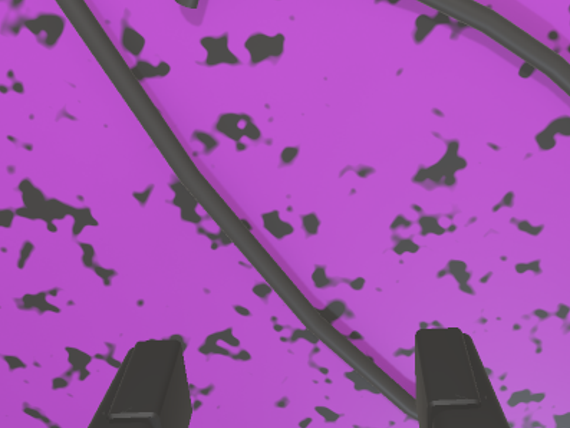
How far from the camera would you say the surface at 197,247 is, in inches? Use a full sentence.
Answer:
Measured from the camera, the surface at 197,247 is 8.7 inches away.
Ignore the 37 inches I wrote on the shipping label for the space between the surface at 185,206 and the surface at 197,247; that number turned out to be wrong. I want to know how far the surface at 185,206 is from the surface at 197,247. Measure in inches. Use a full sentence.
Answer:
The surface at 185,206 and the surface at 197,247 are 0.5 inches apart.
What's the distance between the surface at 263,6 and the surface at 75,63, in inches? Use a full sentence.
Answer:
The segment joining the surface at 263,6 and the surface at 75,63 has a length of 2 inches.
